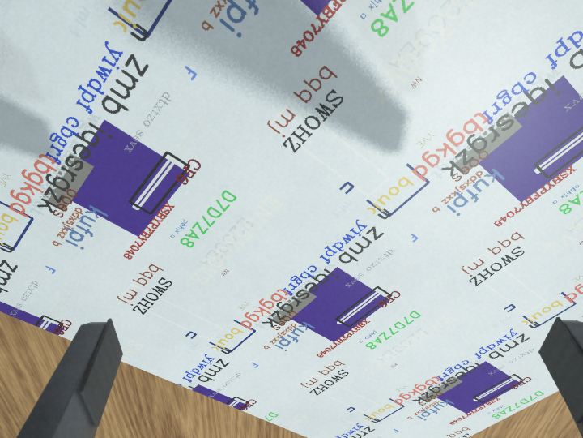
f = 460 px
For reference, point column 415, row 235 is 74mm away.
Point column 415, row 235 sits 74mm from the camera.
